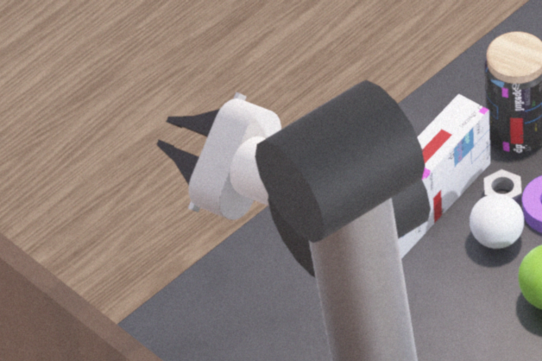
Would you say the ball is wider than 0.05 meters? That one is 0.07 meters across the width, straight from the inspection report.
yes
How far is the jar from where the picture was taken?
roughly 5.27 meters
